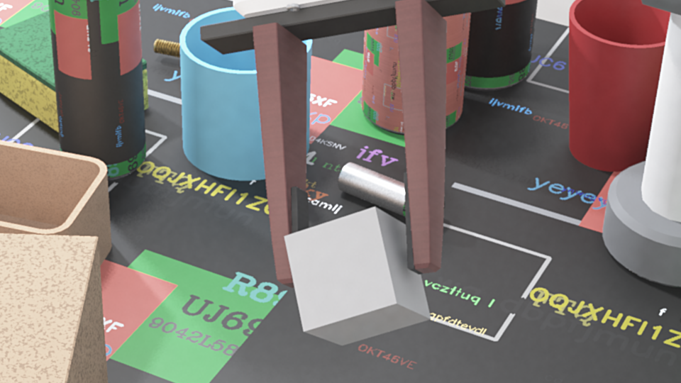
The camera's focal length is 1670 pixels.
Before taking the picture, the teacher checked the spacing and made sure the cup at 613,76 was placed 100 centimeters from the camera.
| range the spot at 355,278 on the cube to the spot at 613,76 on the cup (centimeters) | 47 |
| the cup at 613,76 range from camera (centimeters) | 100 |
